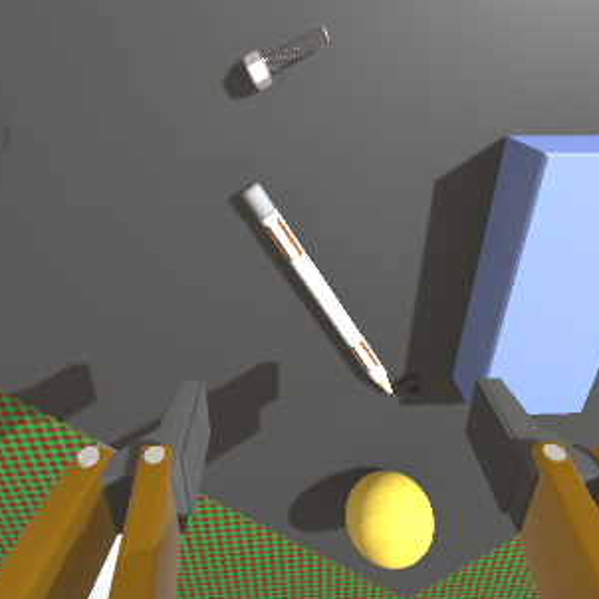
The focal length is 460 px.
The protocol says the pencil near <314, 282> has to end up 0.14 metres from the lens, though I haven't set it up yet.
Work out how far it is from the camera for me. 0.18 metres
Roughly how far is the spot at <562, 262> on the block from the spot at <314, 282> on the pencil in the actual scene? 0.09 metres
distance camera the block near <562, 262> 0.16 metres
